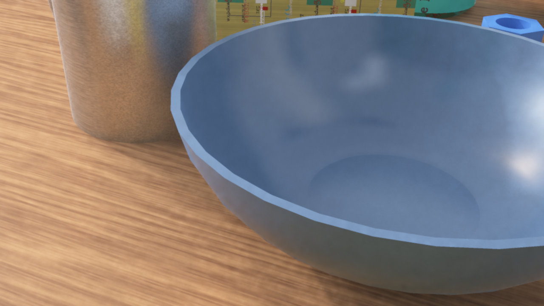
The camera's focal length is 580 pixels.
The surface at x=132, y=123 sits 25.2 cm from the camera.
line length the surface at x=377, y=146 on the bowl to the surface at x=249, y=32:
7.3 cm
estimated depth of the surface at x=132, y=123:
25.2 cm
